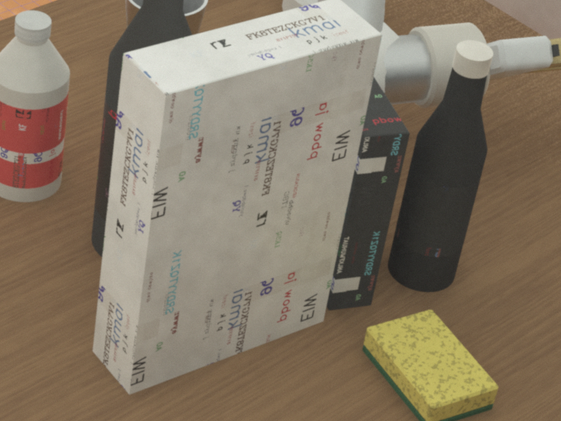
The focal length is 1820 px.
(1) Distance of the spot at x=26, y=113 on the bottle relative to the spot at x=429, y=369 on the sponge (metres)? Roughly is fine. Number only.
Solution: 0.4
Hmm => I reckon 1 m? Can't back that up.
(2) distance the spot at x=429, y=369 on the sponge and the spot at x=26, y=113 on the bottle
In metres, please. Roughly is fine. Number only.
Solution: 0.4
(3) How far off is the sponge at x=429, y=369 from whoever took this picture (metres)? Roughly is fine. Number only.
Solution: 1.5
